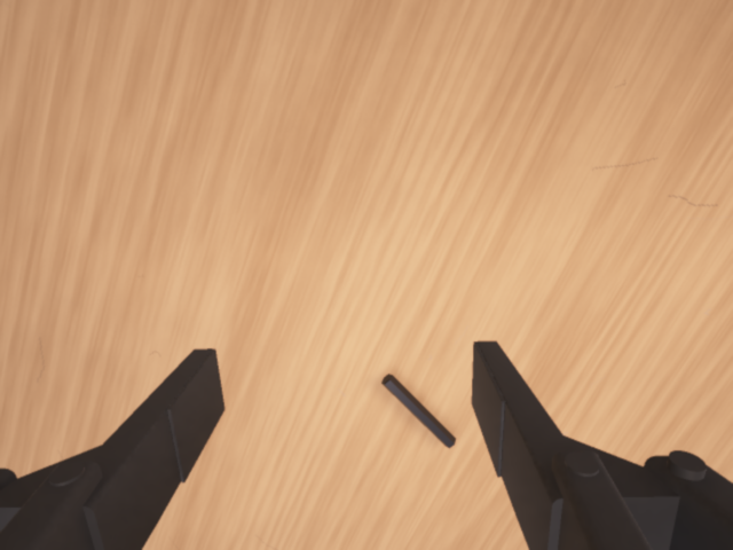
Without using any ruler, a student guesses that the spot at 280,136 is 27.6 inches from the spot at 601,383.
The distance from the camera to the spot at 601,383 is 7.9 inches.
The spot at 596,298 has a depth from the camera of 7.4 inches.
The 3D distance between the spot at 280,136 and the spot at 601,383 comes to 6.8 inches.
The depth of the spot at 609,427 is 8.2 inches.
